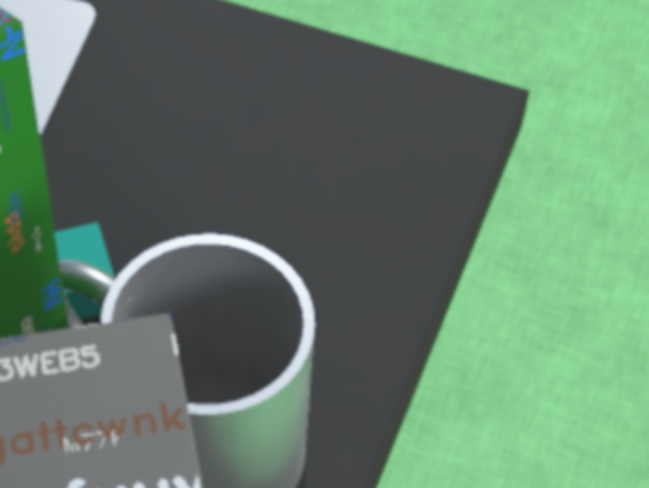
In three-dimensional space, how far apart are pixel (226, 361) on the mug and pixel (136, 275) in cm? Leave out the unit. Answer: 7.5
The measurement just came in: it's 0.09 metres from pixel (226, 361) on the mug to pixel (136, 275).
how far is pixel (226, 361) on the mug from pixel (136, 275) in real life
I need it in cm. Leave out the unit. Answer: 9
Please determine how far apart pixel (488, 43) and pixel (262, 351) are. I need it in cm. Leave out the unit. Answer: 129.7
